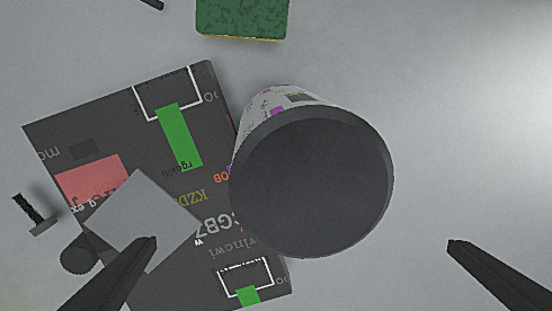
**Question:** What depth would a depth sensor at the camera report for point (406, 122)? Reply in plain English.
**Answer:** Estimated at 238 mm.

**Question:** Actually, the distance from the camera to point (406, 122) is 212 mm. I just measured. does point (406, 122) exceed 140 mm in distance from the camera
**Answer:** Yes

